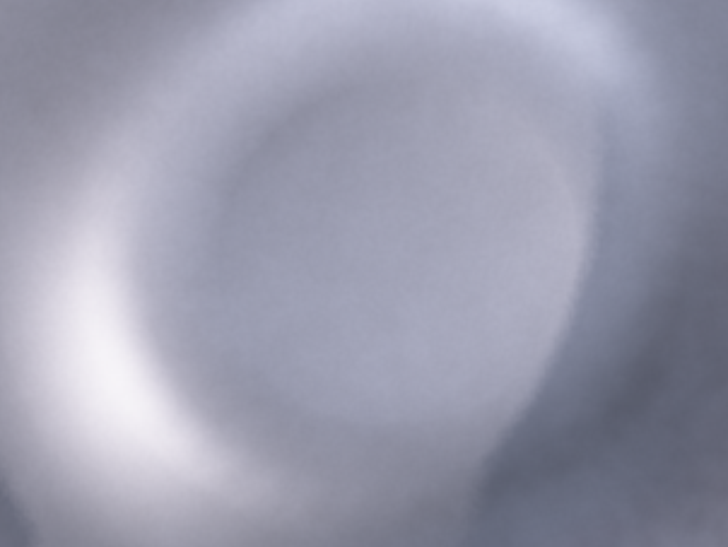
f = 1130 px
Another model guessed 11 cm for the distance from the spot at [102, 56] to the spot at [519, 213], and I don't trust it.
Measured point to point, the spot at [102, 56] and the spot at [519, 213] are 6 cm apart.
